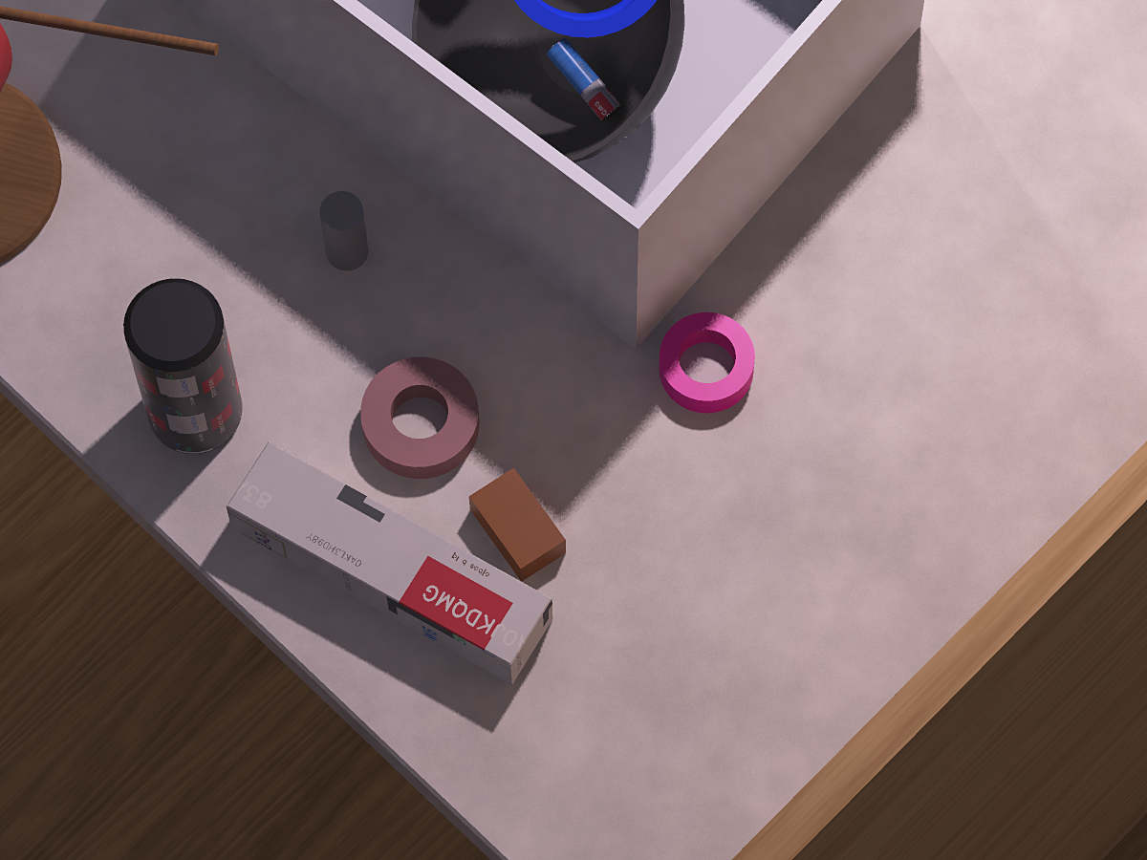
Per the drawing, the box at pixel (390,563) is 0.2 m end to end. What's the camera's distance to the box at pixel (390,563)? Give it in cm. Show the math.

Physical size = 20.0 cm (your figure)
Edge pixels: (242, 481), (536, 644)
Size in pixels = √((536 - 242)² + (644 - 481)²) = 336 px
Focal length ≈ 4240 px
Depth = focal length × physical size / size in pixels = 4240 × 20.0 / 336 = 252.4 cm
